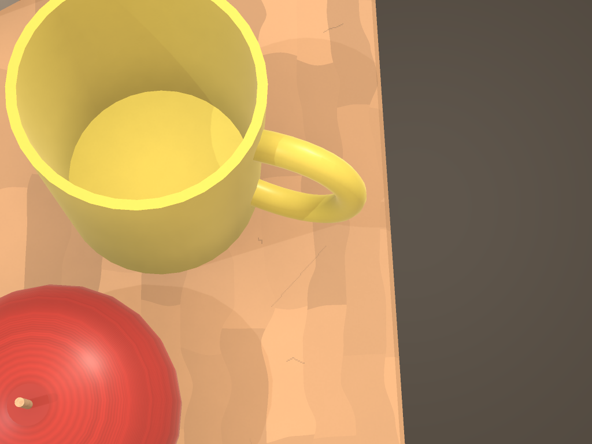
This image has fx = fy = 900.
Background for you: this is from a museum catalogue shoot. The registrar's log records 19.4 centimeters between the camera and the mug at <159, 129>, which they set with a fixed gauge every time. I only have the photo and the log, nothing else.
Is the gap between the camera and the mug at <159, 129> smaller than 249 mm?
yes
